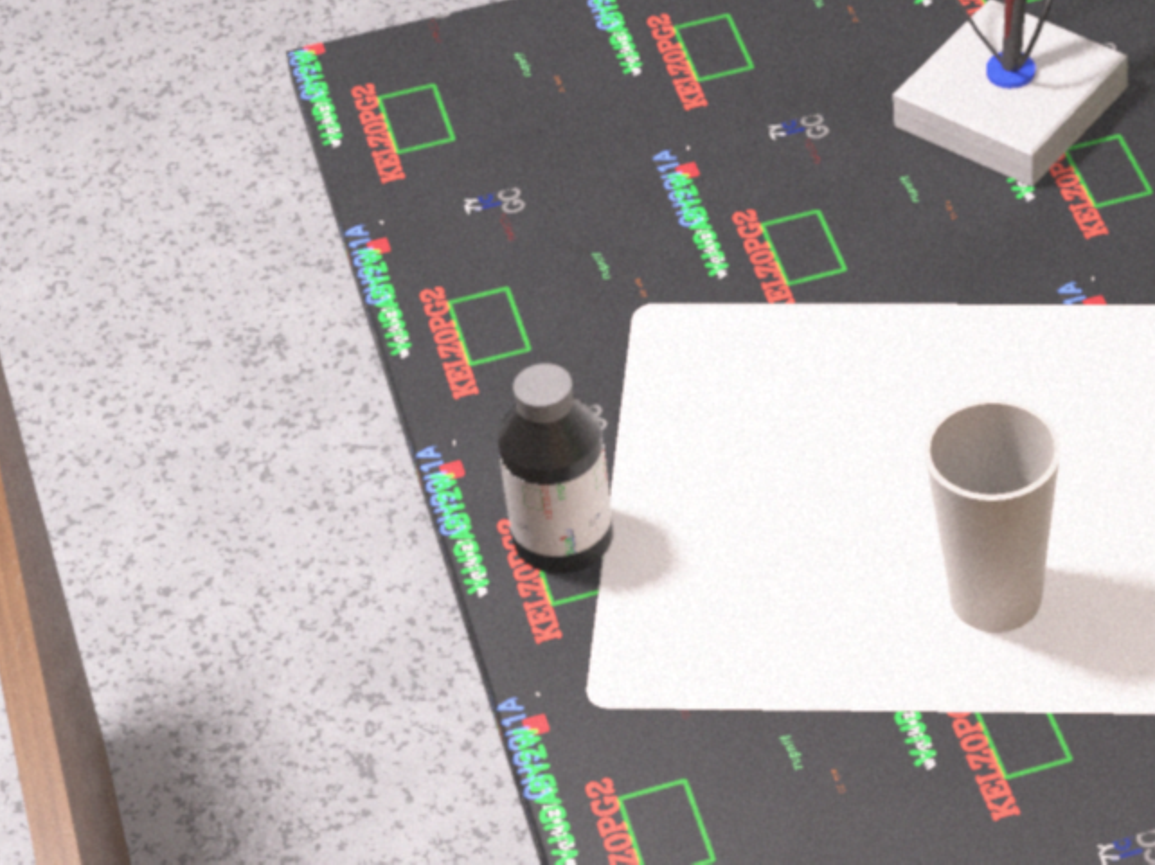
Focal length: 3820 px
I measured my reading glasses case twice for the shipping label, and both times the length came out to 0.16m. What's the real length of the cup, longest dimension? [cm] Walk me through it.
Distance from the camera ≈ 197.5 cm
Opposite edges: (992, 400), (992, 632)
Size in pixels = 632 - 400 = 232 px
Actual size = distance from the camera × size in pixels / focal length = 197.5 × 232 / 3820 = 12.0 cm
